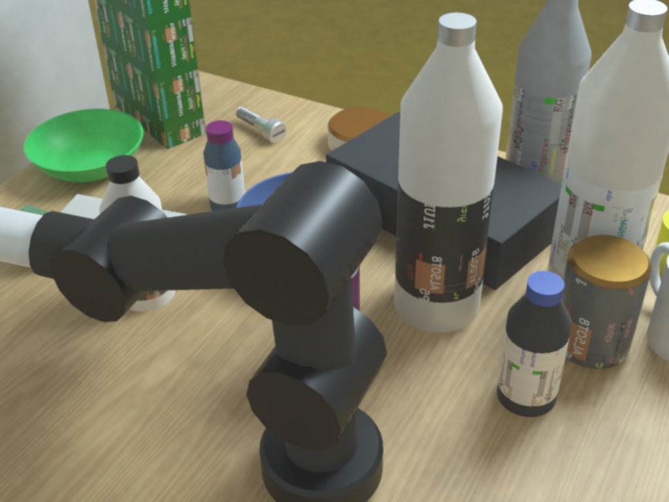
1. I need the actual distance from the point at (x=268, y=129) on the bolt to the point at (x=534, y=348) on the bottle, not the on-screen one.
20.7in
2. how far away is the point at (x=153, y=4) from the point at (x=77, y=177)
8.7in
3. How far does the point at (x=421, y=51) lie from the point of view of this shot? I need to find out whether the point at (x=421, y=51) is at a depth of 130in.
125.3in
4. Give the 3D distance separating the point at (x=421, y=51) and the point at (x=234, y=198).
89.5in
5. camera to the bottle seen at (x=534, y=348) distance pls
29.7in
